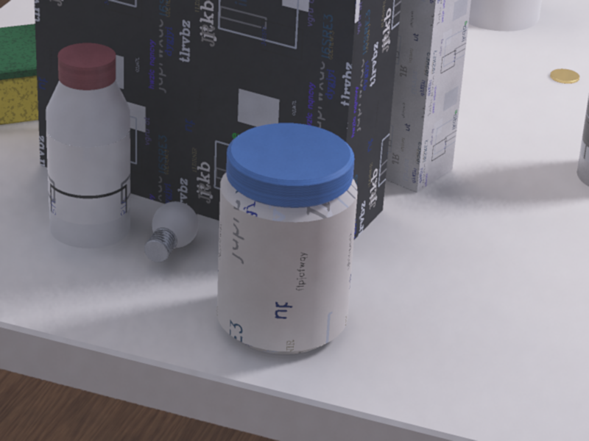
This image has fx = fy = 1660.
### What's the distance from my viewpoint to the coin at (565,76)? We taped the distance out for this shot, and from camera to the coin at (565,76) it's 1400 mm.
1400 mm

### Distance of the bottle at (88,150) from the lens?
Roughly 1096 mm

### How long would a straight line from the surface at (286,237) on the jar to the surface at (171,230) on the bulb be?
Roughly 151 mm

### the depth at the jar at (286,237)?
Roughly 986 mm

